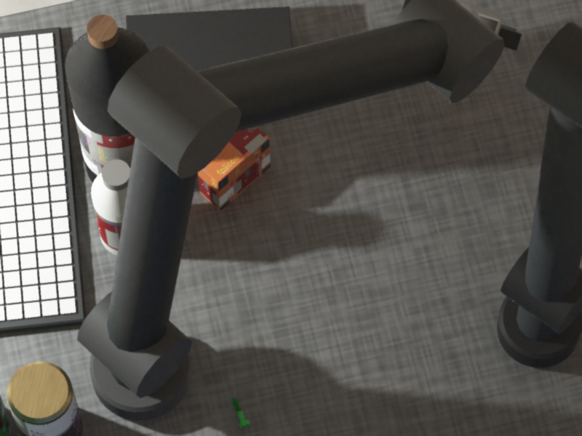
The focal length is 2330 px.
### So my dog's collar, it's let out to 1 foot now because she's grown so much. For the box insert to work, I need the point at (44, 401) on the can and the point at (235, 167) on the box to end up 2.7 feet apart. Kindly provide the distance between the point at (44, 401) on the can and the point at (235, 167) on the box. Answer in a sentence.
Between the point at (44, 401) on the can and the point at (235, 167) on the box, the distance is 1.1 feet.

